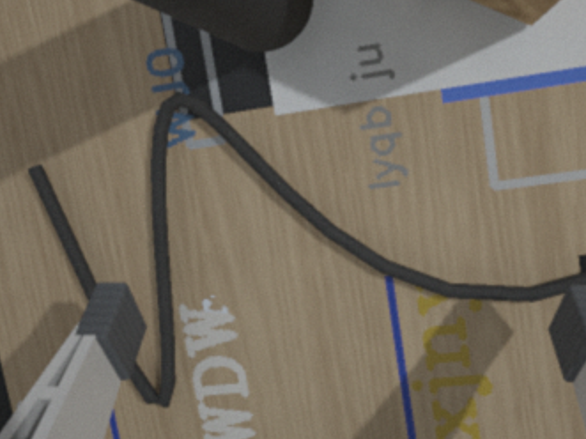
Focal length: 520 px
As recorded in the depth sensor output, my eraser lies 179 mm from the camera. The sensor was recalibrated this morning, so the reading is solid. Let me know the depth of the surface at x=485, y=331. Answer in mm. I'd estimate 151 mm.
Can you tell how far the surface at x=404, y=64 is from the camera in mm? 143 mm or so.
